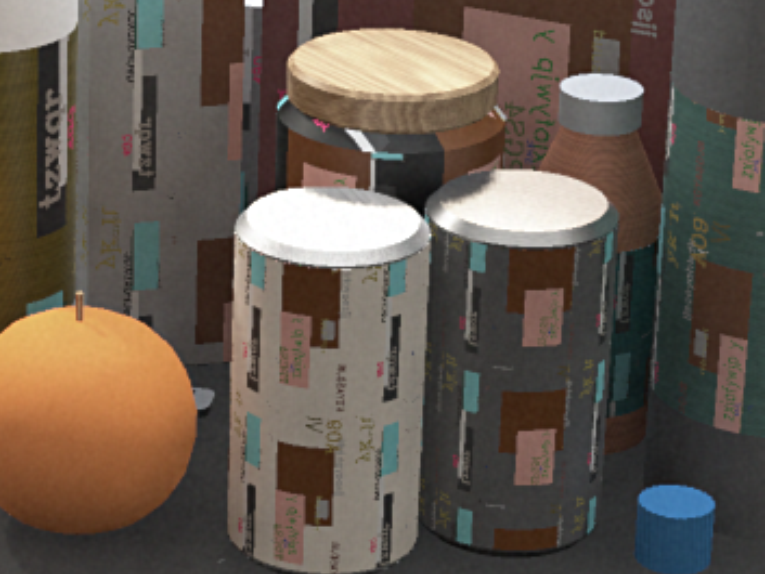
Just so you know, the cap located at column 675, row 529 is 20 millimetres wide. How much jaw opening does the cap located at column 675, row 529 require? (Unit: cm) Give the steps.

Physical span = 2.0 cm (your figure)
There's nothing to calculate: the width is 2.0 cm.
